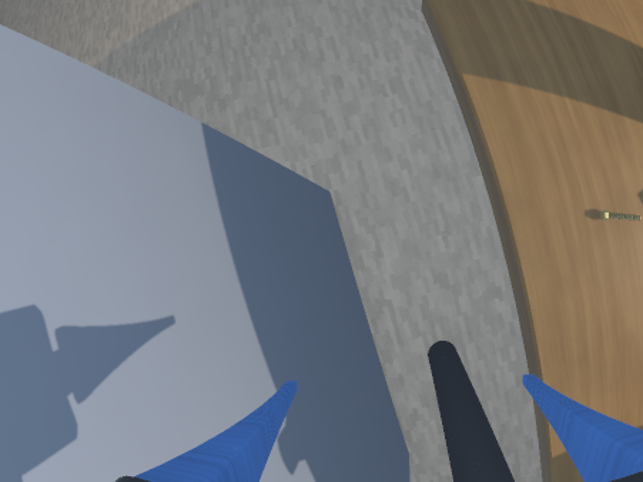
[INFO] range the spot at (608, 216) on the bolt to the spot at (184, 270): 0.31 m
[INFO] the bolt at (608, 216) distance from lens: 0.18 m
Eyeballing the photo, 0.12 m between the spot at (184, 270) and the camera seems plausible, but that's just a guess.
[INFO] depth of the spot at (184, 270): 0.27 m
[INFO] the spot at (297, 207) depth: 0.66 m
